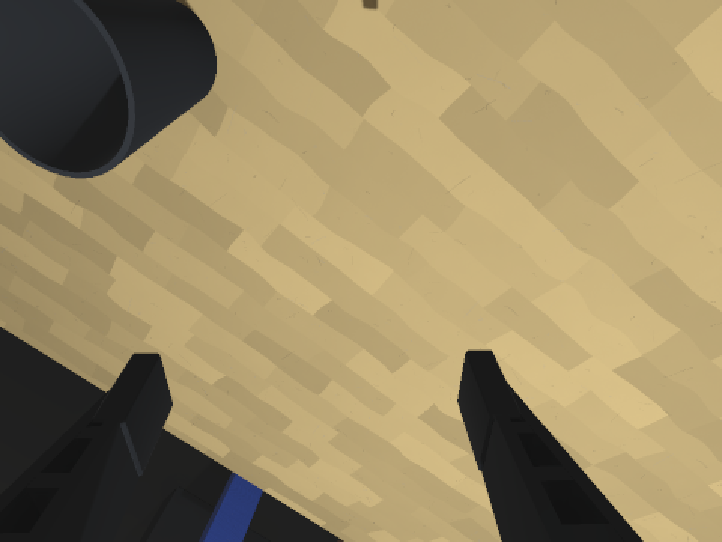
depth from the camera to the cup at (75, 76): 23.5 centimetres.
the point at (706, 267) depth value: 27.1 centimetres.
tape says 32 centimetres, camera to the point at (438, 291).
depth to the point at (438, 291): 32 centimetres.
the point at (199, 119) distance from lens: 28.6 centimetres.
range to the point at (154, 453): 212.2 centimetres.
